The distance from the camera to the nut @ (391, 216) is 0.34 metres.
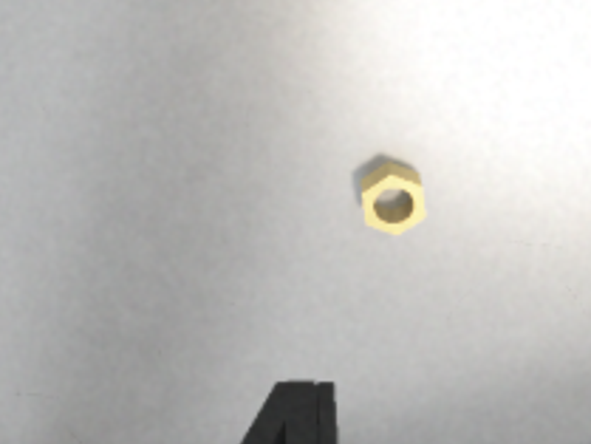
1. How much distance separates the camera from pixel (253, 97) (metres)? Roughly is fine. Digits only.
0.33
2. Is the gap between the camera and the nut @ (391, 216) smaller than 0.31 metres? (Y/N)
N
